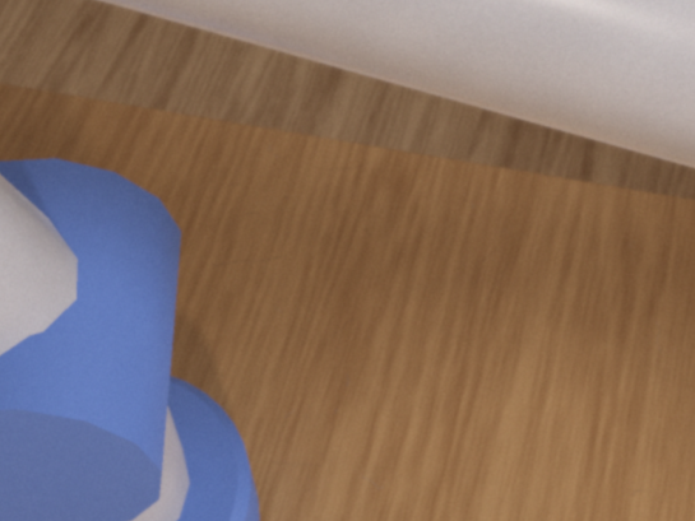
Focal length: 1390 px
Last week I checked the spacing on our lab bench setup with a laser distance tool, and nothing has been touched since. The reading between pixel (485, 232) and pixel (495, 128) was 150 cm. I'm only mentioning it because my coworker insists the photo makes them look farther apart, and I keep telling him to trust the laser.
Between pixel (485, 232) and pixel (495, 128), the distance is 150 cm.
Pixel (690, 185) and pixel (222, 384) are 155.8 cm apart.
